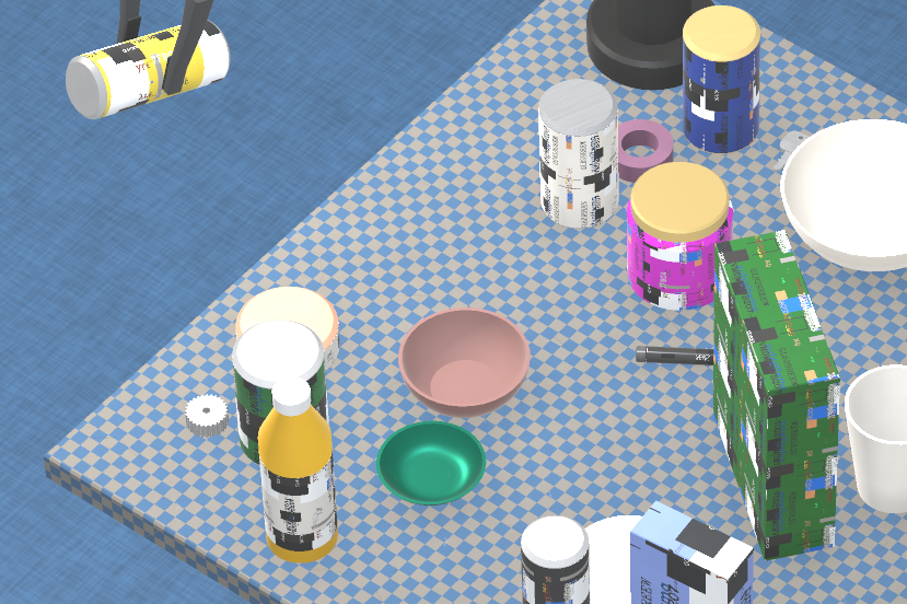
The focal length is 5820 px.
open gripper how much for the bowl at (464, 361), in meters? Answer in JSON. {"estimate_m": 0.11}
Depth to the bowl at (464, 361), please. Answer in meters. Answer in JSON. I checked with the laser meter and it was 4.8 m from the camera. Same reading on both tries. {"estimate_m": 4.8}
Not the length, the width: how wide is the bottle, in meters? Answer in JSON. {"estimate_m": 0.06}
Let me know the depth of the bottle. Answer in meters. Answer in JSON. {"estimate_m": 4.58}
